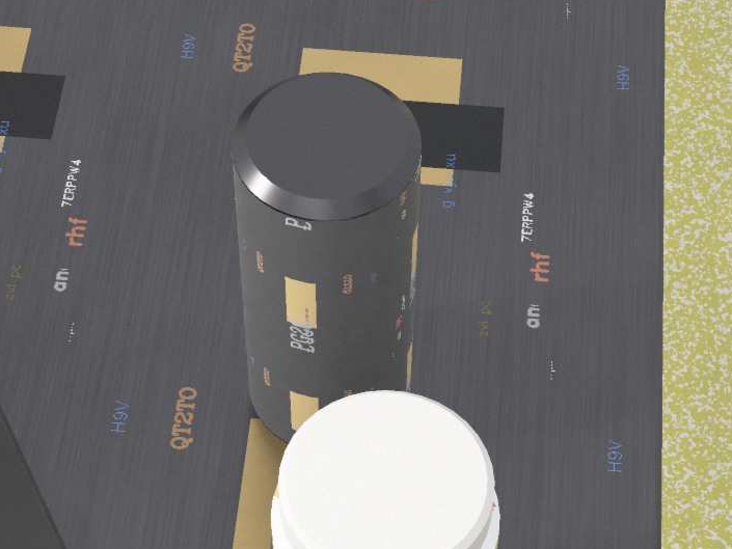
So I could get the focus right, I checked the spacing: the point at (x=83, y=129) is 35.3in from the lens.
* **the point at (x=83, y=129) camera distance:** 35.3in.
